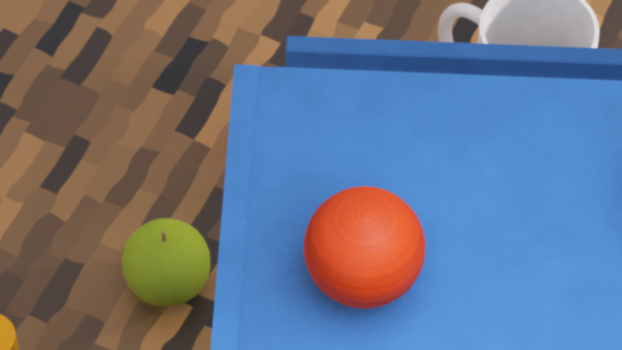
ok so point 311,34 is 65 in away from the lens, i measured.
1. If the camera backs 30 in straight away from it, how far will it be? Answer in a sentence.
Going by the figure you gave, it's 95 in.
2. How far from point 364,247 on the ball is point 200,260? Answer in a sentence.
It comes to 20.2 in.
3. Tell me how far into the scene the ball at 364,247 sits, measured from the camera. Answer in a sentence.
It's 38.7 in away.
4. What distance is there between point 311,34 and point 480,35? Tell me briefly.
Straight line: 7.2 in.
